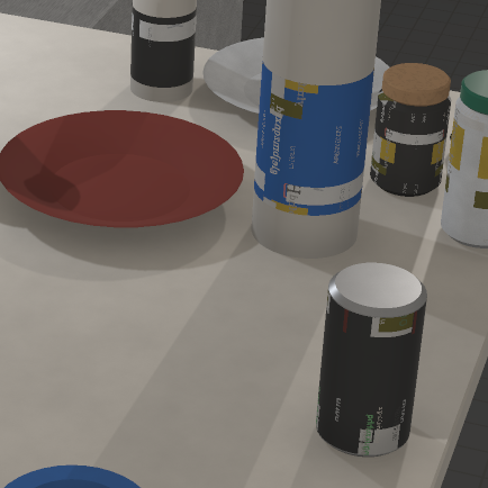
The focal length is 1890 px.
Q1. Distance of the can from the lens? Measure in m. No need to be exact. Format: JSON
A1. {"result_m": 1.3}

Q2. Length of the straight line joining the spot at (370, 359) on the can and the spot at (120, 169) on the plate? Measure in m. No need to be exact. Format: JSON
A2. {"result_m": 0.4}

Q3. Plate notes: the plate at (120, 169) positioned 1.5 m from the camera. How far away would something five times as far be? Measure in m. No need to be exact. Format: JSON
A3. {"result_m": 7.5}

